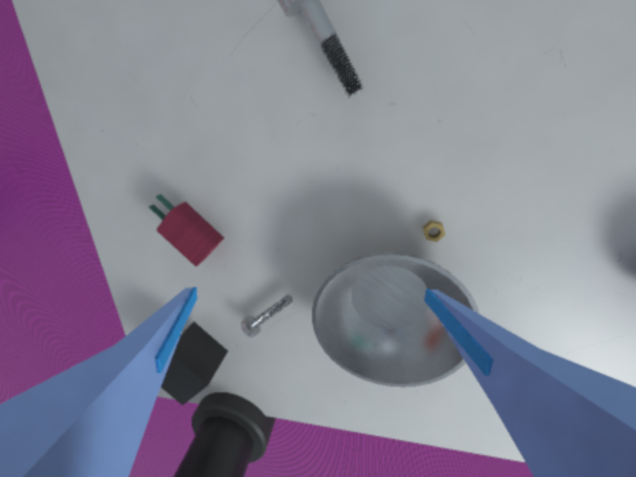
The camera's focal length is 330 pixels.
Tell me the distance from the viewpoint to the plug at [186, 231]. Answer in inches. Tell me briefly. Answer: The depth is 9.8 in.
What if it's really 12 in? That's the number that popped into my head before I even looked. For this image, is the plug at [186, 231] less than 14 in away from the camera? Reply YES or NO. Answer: YES
